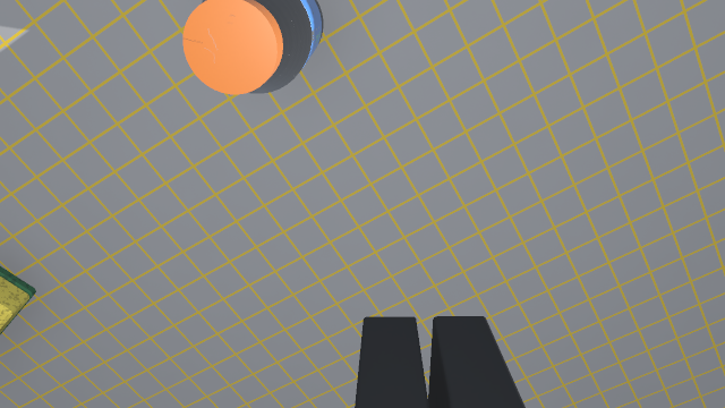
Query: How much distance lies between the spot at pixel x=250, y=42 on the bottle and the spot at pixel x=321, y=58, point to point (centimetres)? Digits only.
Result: 12.1
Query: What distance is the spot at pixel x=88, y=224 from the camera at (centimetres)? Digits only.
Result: 31.2
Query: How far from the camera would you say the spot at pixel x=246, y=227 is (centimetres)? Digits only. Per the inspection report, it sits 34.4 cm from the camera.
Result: 34.4
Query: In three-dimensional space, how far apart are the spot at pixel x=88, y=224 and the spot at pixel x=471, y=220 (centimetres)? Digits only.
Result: 27
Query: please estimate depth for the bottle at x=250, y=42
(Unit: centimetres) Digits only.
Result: 17
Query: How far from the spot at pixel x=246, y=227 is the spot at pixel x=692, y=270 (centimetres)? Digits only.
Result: 33
